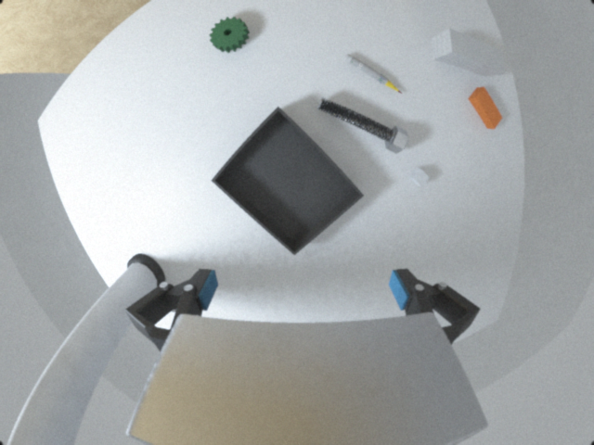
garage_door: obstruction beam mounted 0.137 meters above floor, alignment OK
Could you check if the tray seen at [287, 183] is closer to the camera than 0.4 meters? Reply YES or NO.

YES.

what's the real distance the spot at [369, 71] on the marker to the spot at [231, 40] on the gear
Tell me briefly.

0.186 meters or so.

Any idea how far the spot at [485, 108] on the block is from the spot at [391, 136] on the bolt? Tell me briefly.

About 0.186 meters.

